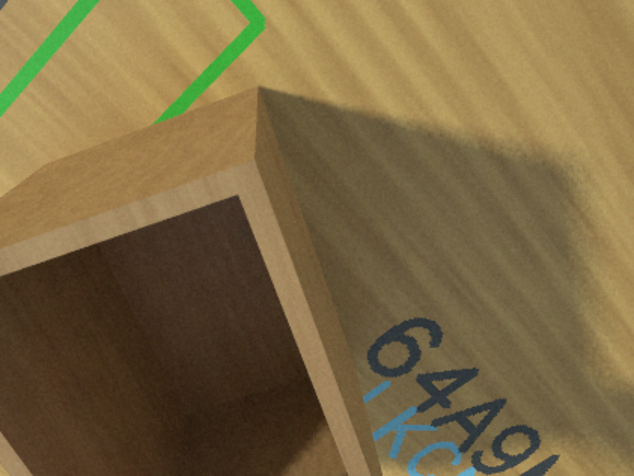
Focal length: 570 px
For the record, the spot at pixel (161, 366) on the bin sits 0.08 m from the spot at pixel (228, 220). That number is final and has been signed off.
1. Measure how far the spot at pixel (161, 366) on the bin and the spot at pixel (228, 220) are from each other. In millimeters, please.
80 millimetres
